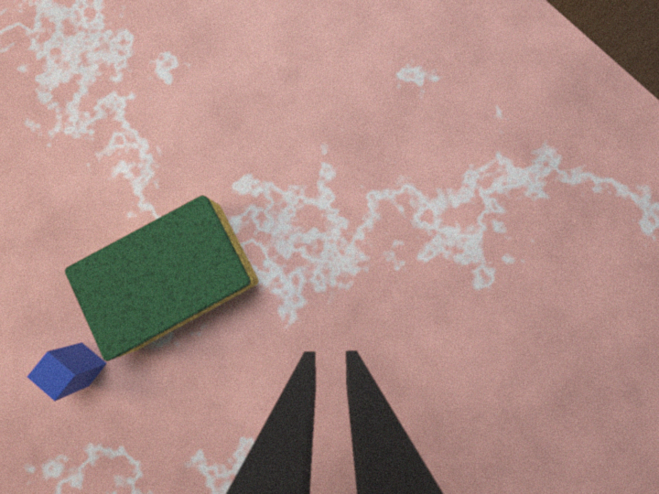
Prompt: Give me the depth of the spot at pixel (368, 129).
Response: about 230 millimetres

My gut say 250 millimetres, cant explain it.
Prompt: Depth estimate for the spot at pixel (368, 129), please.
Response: about 230 millimetres

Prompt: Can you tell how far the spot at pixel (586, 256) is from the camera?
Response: about 216 millimetres

